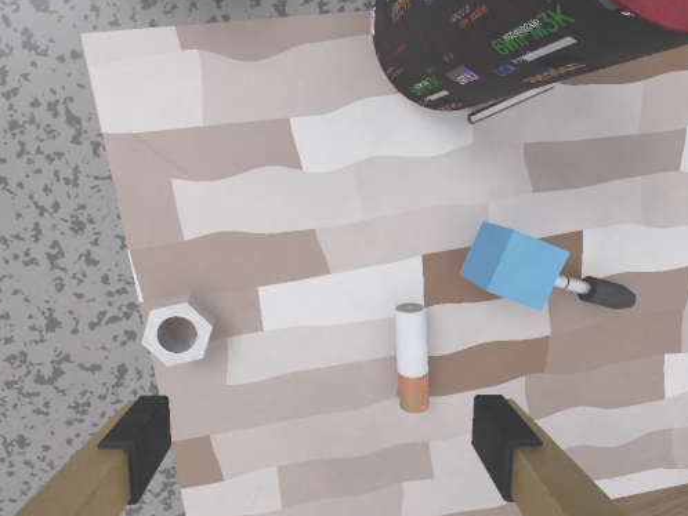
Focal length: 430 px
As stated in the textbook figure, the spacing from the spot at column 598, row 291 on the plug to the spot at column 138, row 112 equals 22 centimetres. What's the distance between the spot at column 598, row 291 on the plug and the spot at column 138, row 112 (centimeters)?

22 centimetres

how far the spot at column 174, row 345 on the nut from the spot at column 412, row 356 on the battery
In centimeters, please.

10.6 centimetres

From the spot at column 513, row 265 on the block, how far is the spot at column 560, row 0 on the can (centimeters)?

11.7 centimetres

